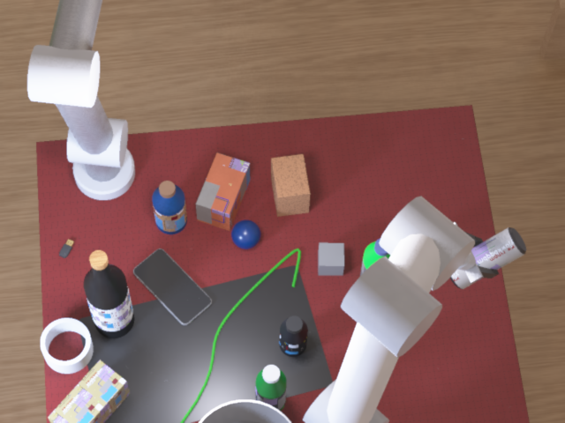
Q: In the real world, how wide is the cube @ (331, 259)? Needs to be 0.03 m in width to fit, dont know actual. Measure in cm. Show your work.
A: Distance from the camera ≈ 273.6 cm
Endpoints: (318, 259), (343, 259)
Size in pixels = 343 - 318 = 25 px
Focal length ≈ 1440 px
Real size = distance from the camera · size in pixels / focal length = 273.6 · 25 / 1440 = 4.8 cm
